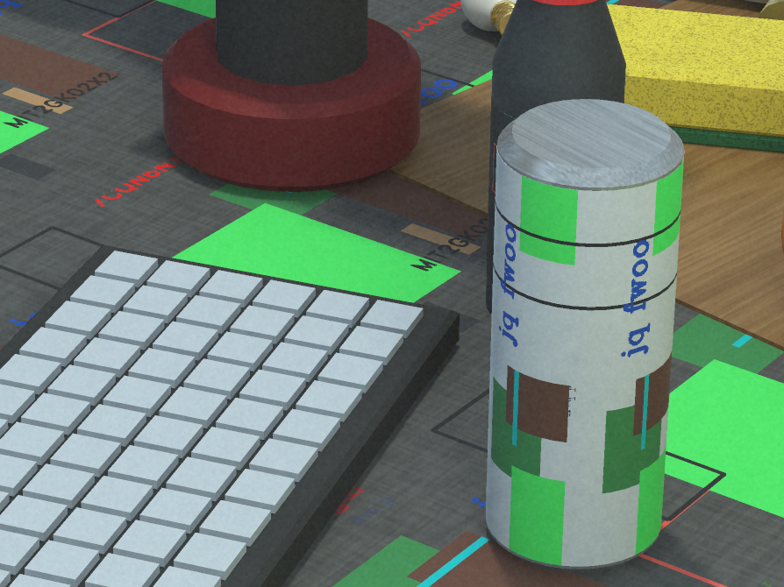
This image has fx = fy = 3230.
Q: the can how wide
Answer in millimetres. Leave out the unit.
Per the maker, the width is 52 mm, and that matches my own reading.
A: 52
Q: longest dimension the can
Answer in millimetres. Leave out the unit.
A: 140
